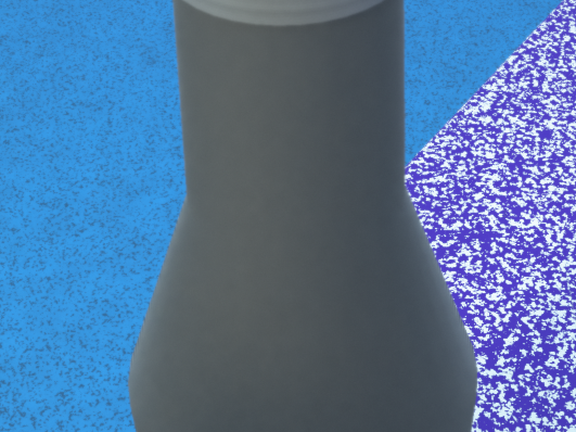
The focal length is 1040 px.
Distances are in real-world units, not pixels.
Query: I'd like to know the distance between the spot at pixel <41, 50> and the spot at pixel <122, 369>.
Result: approximately 94.4 centimetres
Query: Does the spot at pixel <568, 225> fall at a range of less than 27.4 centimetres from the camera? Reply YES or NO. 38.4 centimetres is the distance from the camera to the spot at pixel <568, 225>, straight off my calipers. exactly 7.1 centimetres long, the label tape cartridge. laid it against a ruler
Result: NO
